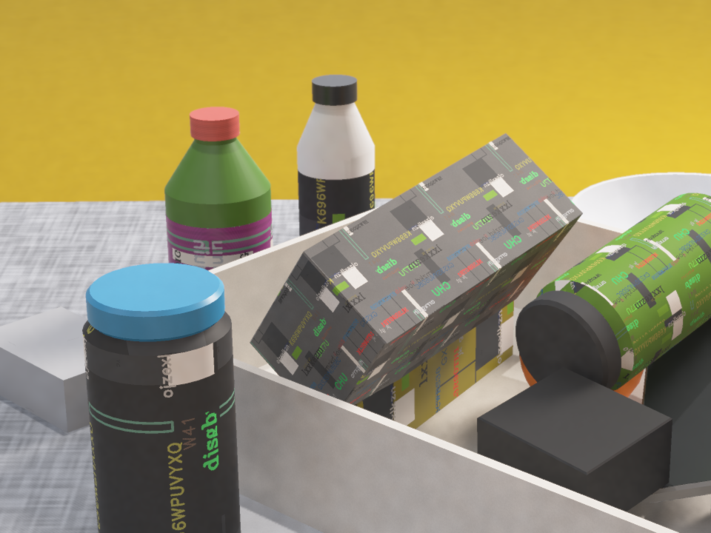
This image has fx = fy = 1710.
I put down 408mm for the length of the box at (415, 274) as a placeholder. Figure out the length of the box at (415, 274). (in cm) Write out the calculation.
Distance ≈ 93.1 cm
Endpoints: (273, 369), (549, 178)
Size in pixels = sqrt((549 - 273)^2 + (369 - 178)^2) = 336 px
Actual size = distance * size in pixels / focal length = 93.1 * 336 / 1710 = 18.3 cm
